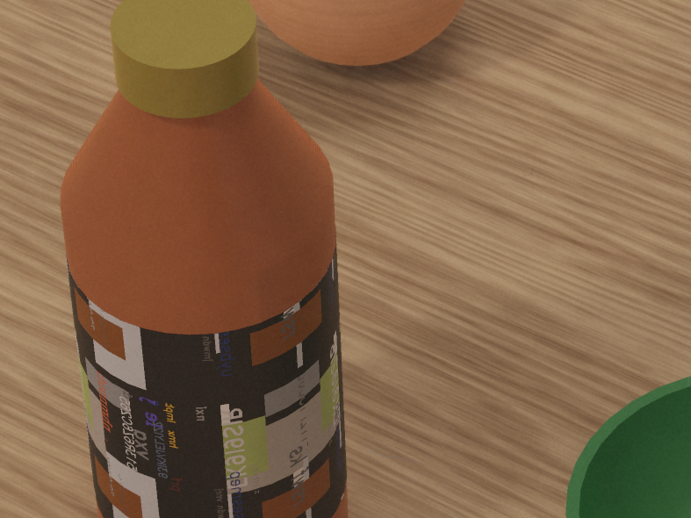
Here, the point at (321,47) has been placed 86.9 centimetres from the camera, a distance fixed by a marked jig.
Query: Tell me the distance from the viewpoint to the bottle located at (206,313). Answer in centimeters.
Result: 68.5
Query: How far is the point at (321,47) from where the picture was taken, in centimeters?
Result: 86.9
